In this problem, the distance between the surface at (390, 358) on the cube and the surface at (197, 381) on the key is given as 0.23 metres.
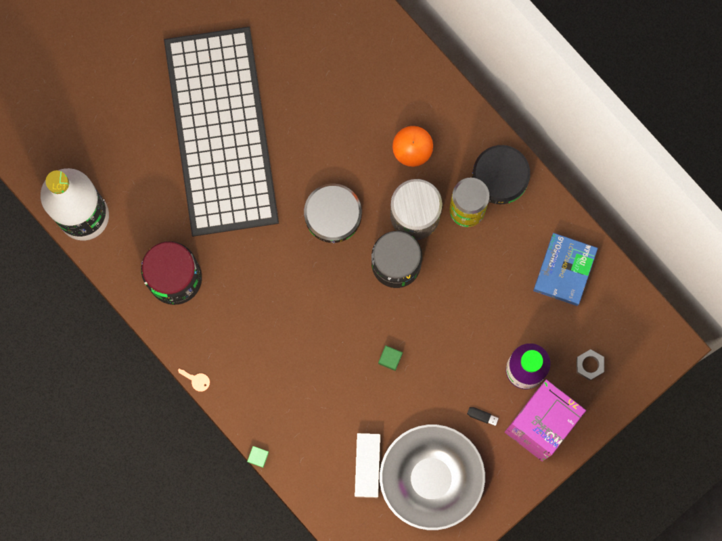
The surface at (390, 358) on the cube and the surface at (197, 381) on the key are 0.23 metres apart.
